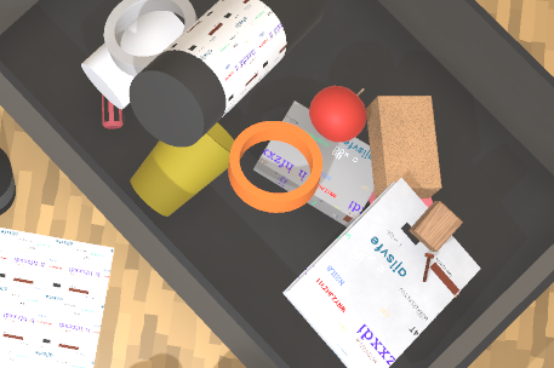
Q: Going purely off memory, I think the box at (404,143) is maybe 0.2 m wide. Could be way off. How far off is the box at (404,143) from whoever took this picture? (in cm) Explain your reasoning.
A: Real size ≈ 6.8 cm
Opposite edges: (370, 150), (435, 143)
Size in pixels = √((435 - 370)² + (150 - 143)²) = 65 px
Focal length ≈ 1870 px
Distance = focal length × real size / size in pixels = 1870 × 6.8 / 65 = 195.6 cm
